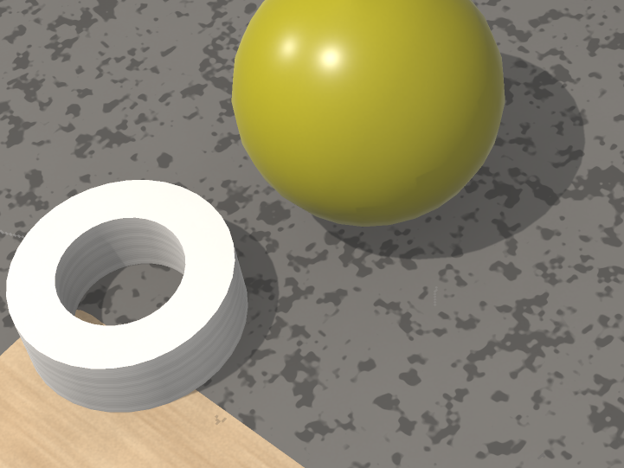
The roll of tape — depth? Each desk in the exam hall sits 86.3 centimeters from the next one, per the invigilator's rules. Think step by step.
Real span ~ 5.4 cm
Opposite edges: (24, 344), (234, 247)
Span in pixels = sqrt((234 - 24)**2 + (344 - 247)**2) = 231 px
Focal length ~ 1760 px
Depth = focal length * real span / span in pixels = 1760 * 5.4 / 231 = 41.1 cm
